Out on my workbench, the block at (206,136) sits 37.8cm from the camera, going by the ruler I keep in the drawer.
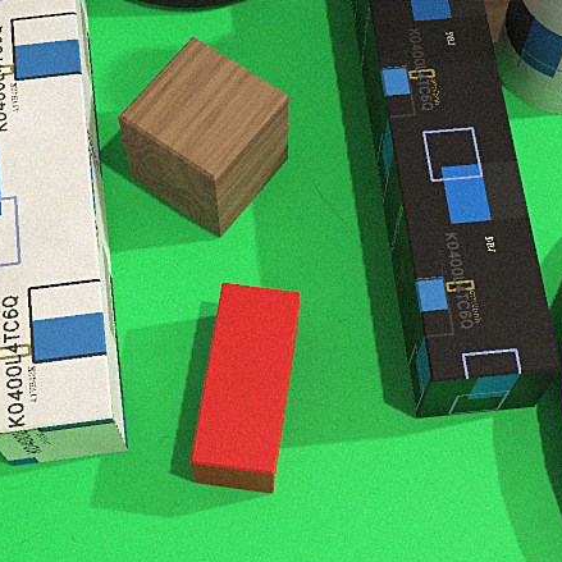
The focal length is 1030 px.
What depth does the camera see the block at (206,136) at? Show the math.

Distance from the camera = 37.8 cm (given)
So the depth is 37.8 cm.
